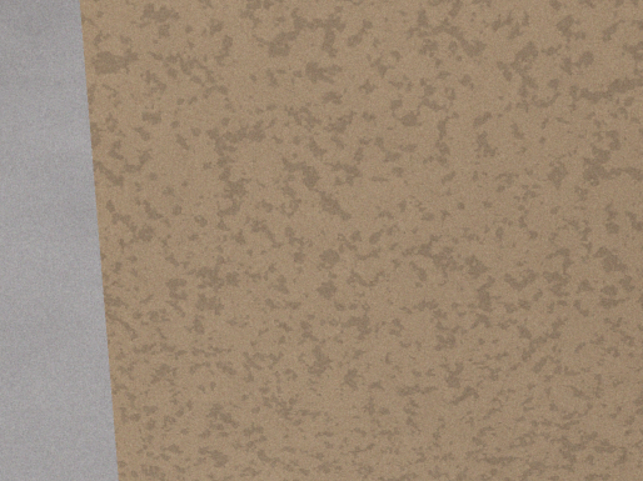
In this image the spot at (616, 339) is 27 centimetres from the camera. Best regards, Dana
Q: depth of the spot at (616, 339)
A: 27 centimetres
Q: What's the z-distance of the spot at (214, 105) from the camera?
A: Roughly 24 centimetres
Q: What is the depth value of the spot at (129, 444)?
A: Roughly 30 centimetres
